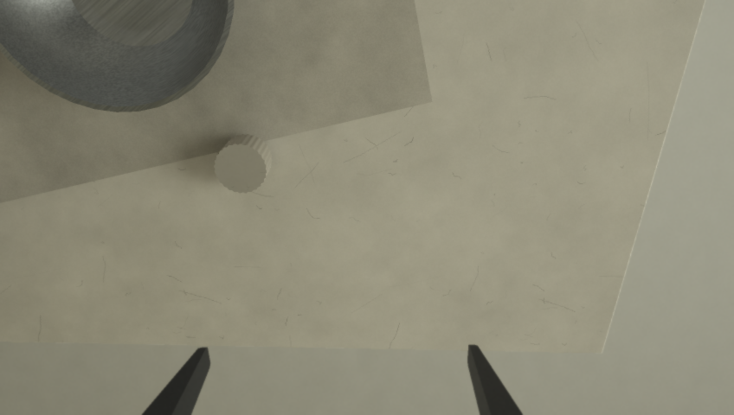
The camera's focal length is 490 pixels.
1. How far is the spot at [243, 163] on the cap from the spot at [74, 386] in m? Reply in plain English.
1.585 metres or so.
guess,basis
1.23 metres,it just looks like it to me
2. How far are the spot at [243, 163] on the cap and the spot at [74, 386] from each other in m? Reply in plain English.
They're about 1.585 metres apart.
